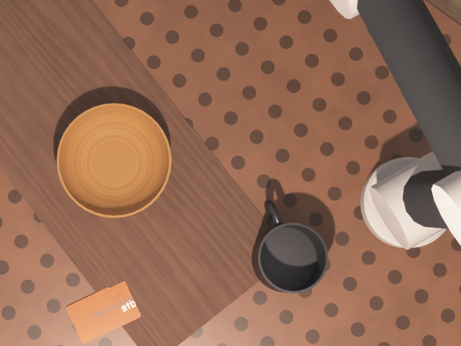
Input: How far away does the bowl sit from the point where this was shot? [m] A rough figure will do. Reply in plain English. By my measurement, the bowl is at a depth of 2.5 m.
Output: Depth: 2.5 m.
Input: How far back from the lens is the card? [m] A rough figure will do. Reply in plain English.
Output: The depth is 2.5 m.
